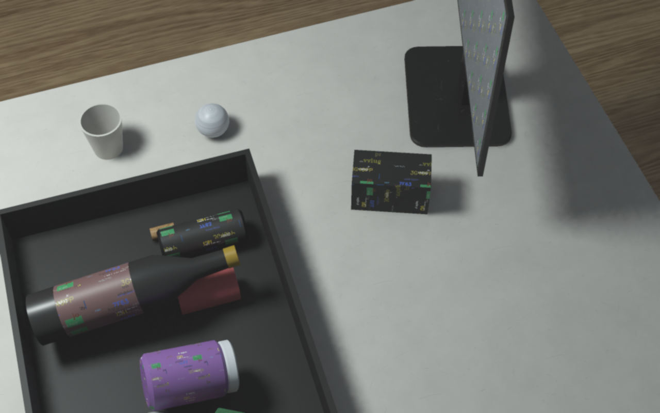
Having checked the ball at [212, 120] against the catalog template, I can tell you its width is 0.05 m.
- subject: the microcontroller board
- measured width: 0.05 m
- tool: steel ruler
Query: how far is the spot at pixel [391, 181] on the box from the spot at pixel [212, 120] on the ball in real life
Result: 0.29 m.
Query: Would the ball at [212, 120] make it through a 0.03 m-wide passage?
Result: No.
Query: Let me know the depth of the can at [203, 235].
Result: 1.45 m.
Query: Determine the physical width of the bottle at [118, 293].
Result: 0.07 m.
